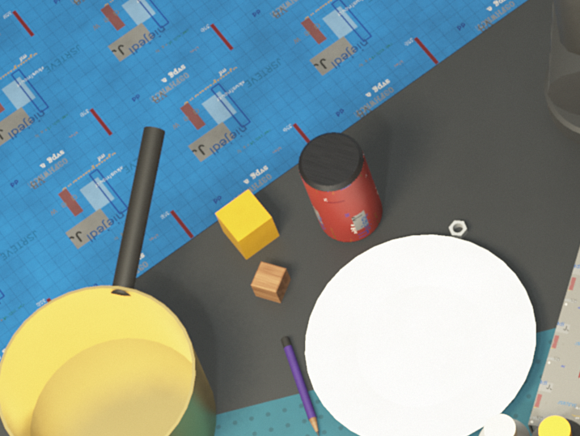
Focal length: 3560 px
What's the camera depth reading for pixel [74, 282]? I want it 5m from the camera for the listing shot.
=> Depth: 4.39m.
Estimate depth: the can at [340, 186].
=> 3.51m, roughly.
